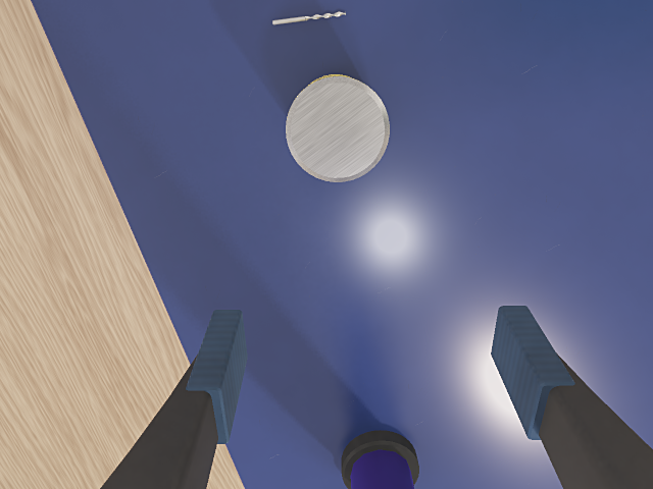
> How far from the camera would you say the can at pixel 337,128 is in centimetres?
34.6
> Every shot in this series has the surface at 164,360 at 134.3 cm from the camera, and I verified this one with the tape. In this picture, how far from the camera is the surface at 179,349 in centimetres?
133.2
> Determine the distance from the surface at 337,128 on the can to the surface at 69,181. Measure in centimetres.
104.1
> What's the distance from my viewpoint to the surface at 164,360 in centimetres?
134.3
